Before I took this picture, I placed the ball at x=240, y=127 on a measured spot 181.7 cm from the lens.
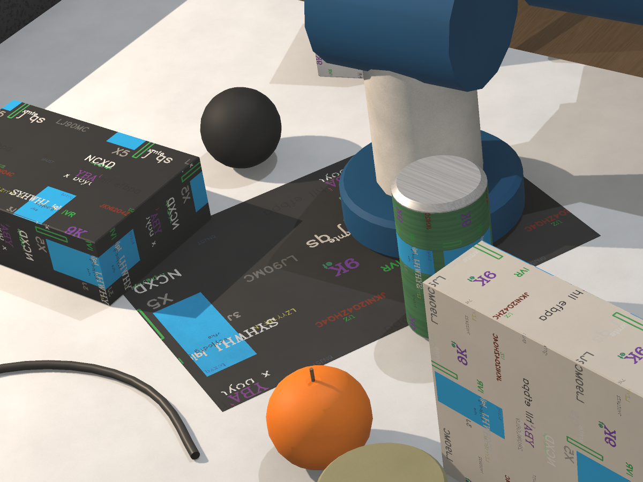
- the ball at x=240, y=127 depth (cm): 181.7
